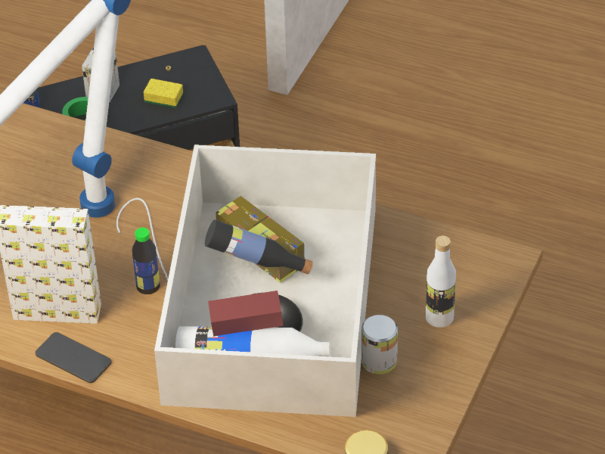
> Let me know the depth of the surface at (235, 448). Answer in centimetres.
493 centimetres
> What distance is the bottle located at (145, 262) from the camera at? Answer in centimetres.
410 centimetres
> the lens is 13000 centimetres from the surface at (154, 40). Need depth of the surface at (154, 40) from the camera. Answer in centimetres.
About 608 centimetres, going by the photo. Is 13000 centimetres a typo?
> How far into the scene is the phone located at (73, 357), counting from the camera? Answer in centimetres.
404 centimetres
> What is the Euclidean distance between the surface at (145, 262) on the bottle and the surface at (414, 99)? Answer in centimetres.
194 centimetres
